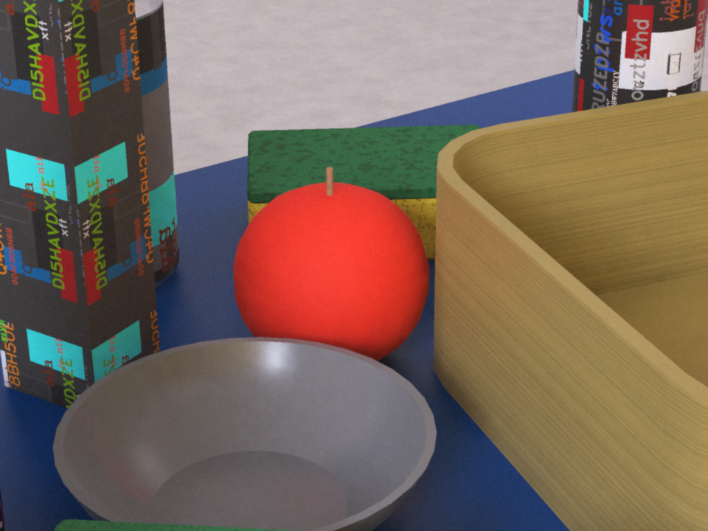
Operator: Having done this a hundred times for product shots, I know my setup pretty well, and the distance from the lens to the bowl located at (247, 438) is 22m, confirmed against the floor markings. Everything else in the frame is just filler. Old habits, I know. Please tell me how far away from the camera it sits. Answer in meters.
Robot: Roughly 0.542m. The 22m figure must have the wrong number or unit.
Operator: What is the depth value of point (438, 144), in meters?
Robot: 0.7m
